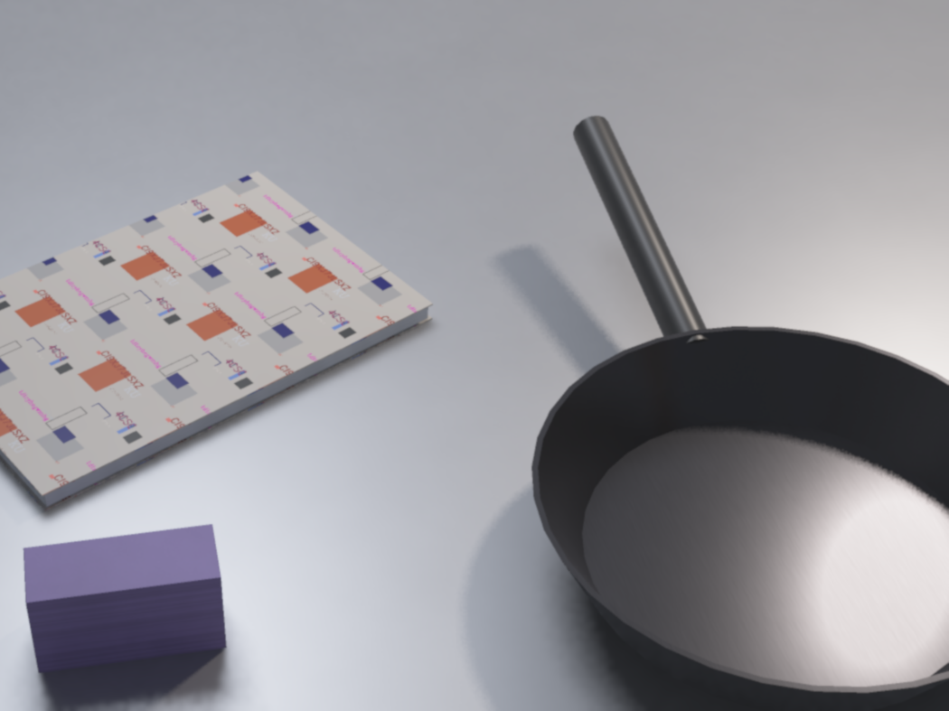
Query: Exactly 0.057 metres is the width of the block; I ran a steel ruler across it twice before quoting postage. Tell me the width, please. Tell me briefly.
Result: 0.057 metres
